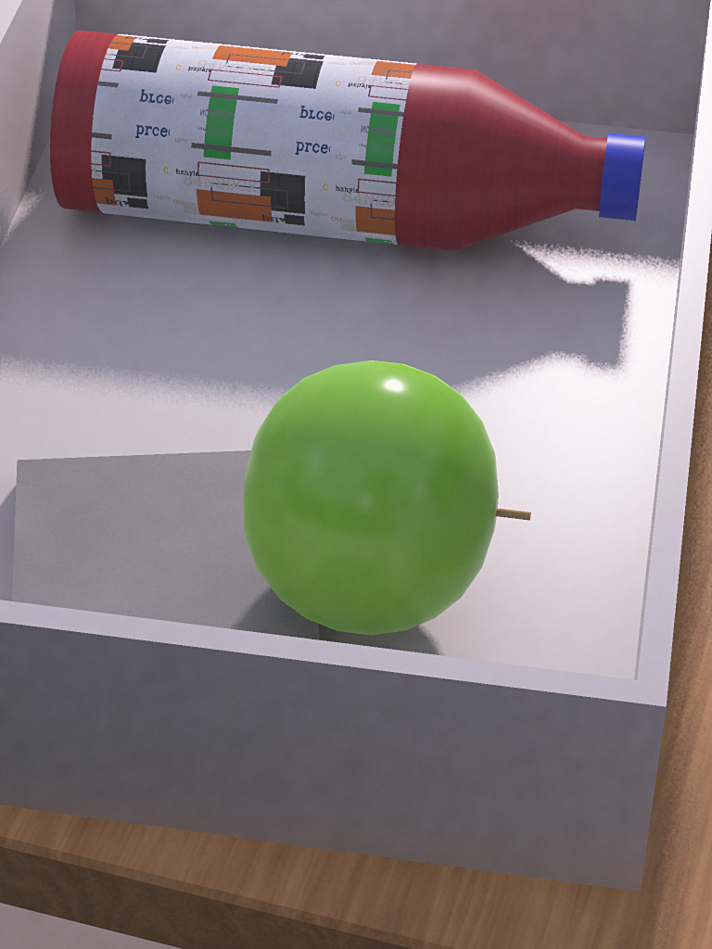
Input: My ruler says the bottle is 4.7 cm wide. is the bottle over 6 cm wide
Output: No
